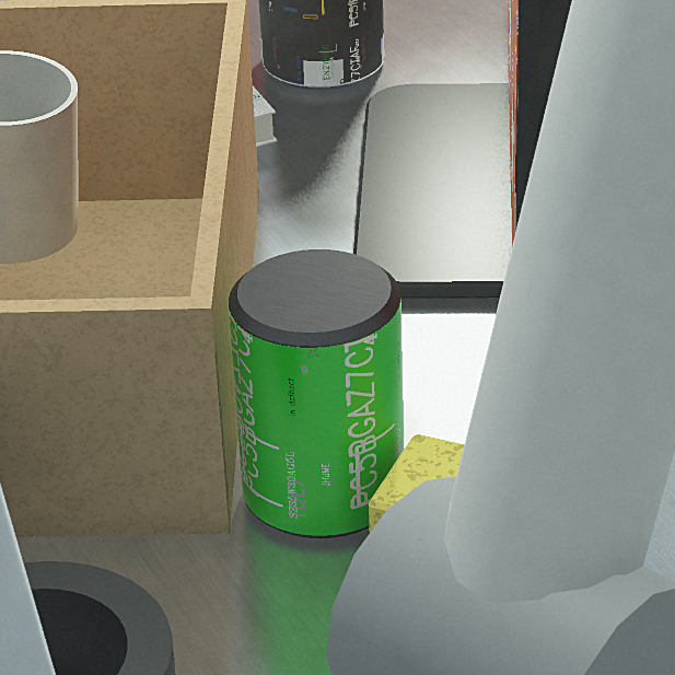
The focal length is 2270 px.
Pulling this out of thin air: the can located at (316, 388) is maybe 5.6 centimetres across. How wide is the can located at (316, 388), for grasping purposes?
~7.2 centimetres
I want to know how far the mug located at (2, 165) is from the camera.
~106.9 centimetres
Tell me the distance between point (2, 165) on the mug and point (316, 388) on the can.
~21.6 centimetres
